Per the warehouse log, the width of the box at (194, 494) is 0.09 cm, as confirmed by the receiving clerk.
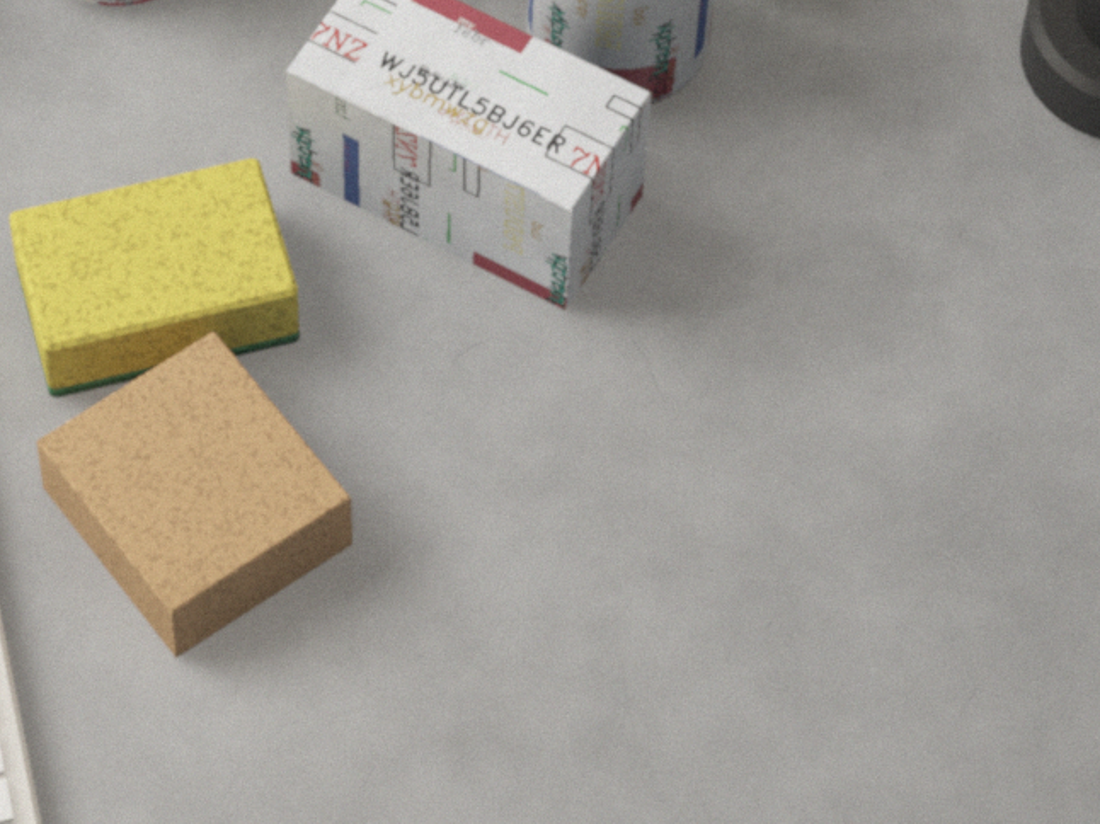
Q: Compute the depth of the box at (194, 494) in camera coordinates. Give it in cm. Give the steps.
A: 0.09 cm can't be right, so I'll go by the picture.
True size ~ 8.6 cm
Endpoints: (102, 564), (286, 420)
Size in the image = sqrt((286 - 102)**2 + (564 - 420)**2) = 234 px
Focal length ~ 4270 px
Depth = focal length * true size / size in the image = 4270 * 8.6 / 234 = 156.9 cm
